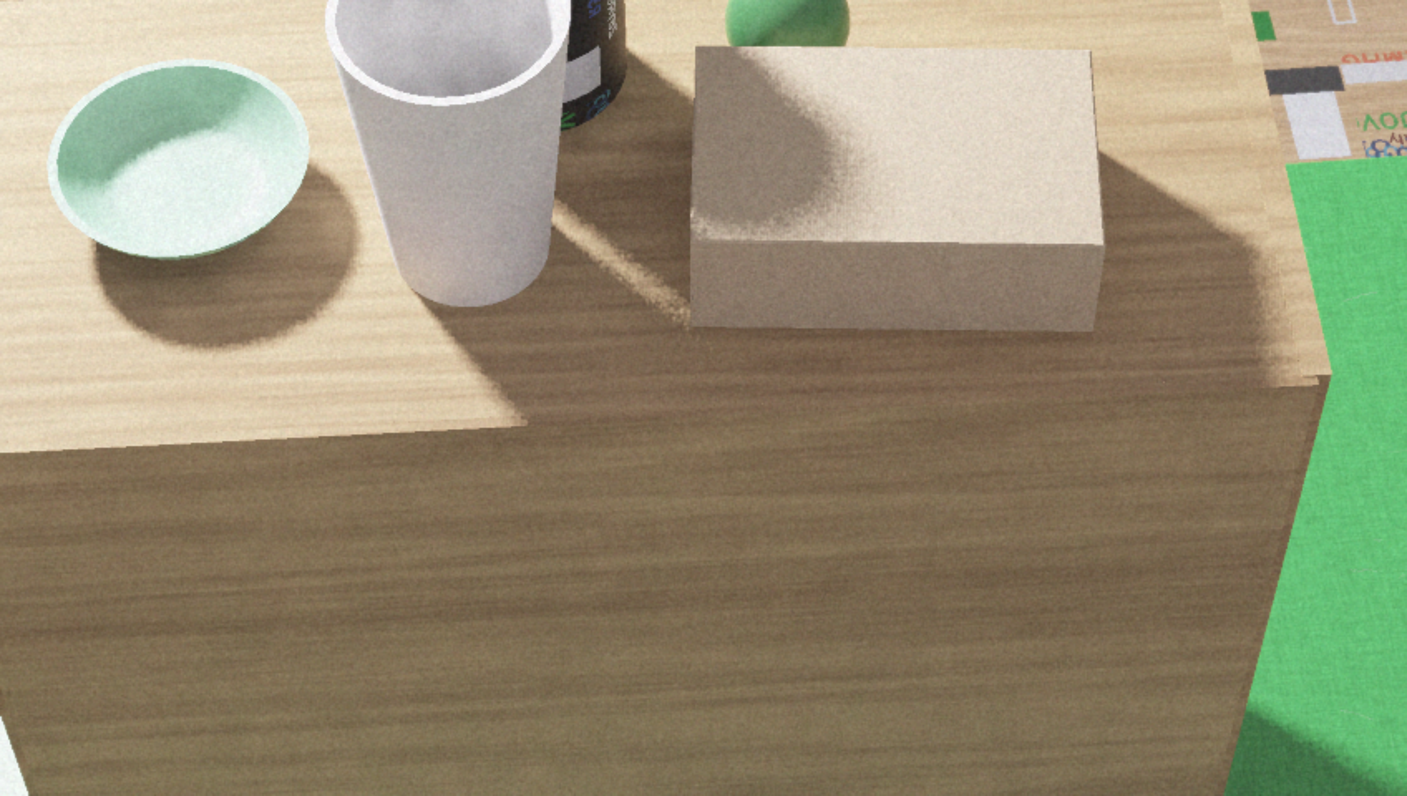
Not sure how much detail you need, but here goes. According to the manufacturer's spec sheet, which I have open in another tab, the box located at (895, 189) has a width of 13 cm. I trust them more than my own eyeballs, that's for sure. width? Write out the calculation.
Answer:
Actual span ≈ 13.0 cm (as stated)
Answer: 13.0 cm
